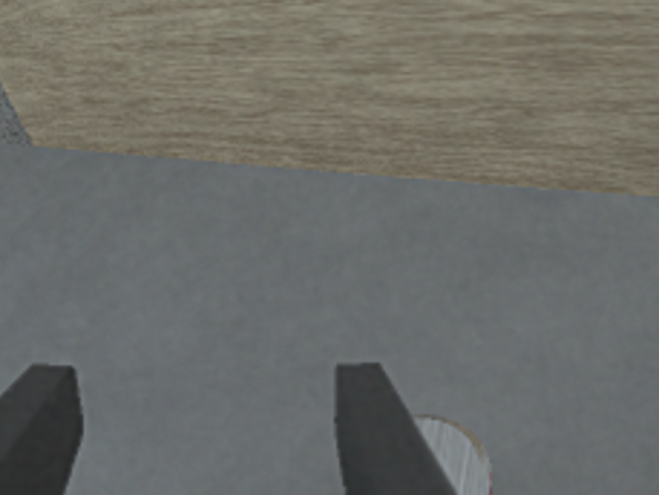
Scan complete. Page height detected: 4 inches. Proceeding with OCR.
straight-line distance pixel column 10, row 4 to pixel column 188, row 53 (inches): 13
